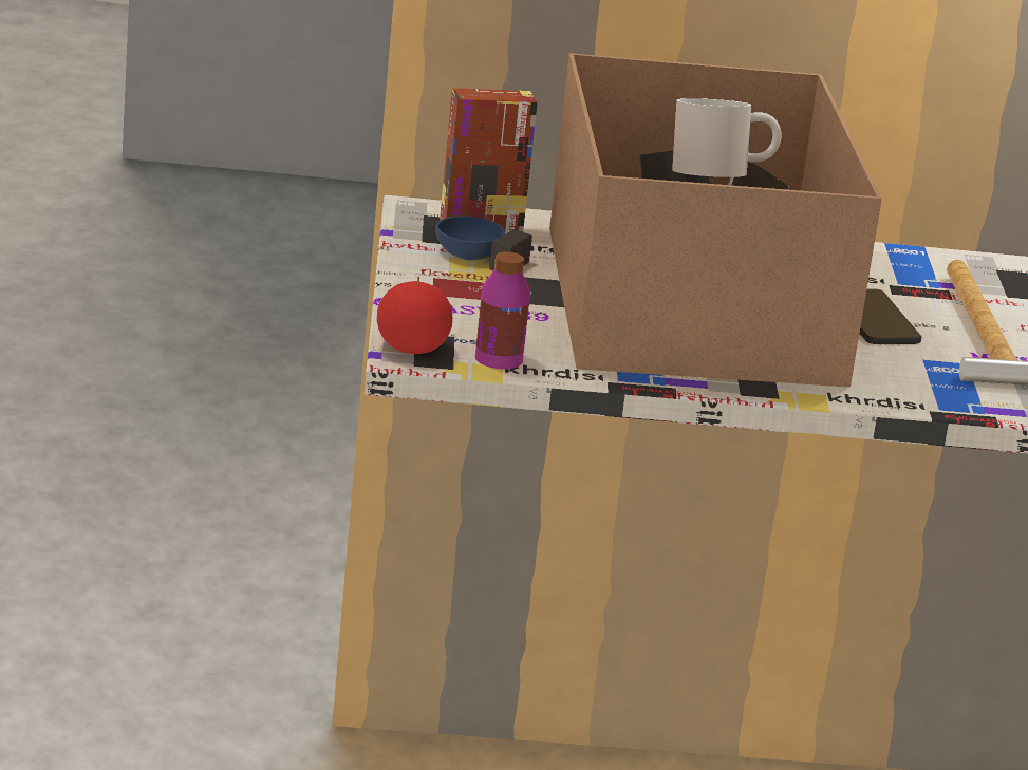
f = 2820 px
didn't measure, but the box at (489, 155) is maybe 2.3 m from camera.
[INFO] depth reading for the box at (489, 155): 3.26 m
